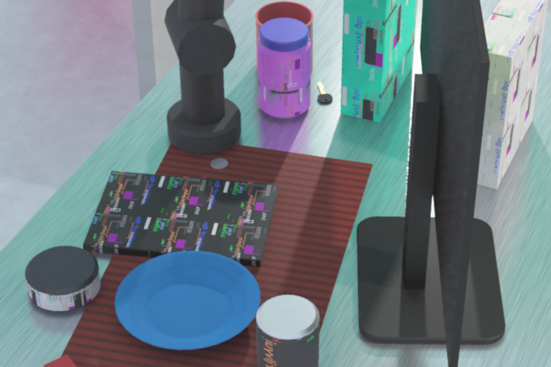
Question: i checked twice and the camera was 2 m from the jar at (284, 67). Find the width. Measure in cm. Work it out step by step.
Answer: Distance from the camera = 200.0 cm (as stated)
Endpoints: (258, 68), (310, 68)
Apparent span = 310 - 258 = 52 px
Focal length ≈ 1390 px
Real span = distance from the camera * apparent span / focal length = 200.0 * 52 / 1390 = 7.5 cm
